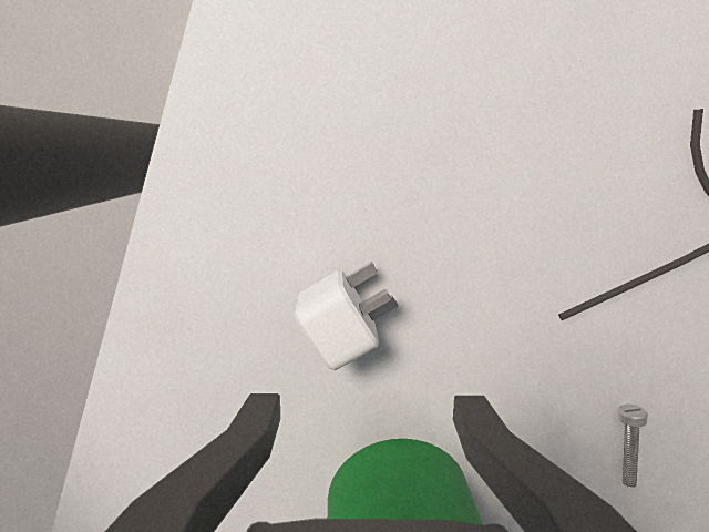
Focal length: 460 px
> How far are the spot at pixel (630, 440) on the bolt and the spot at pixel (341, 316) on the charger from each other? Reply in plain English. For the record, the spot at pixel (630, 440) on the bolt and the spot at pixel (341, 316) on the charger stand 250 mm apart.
250 mm
